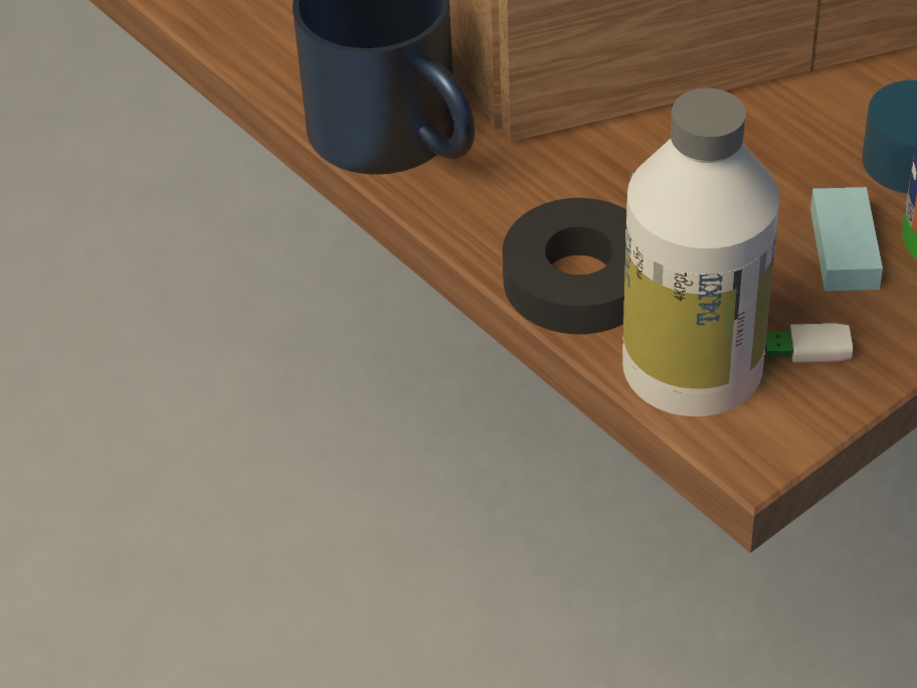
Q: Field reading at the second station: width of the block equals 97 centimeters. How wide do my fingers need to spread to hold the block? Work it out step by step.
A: 97 centimeters can't be right, so I'll go by the picture.
Depth ≈ 101.8 cm
Edges: (816, 244), (874, 234)
Apparent span = √((874 - 816)² + (244 - 234)²) = 59 px
Focal length ≈ 2160 px
True span = depth · apparent span / focal length = 101.8 · 59 / 2160 = 2.8 cm
